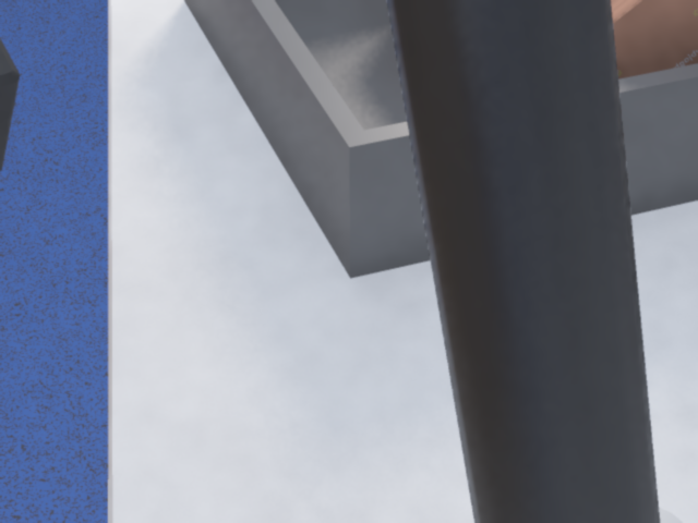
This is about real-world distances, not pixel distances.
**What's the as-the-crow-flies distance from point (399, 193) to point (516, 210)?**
410 millimetres.

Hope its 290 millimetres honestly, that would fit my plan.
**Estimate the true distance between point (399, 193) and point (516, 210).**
410 millimetres.

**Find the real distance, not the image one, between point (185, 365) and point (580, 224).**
398 millimetres.

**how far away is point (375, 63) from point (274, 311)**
229 millimetres.

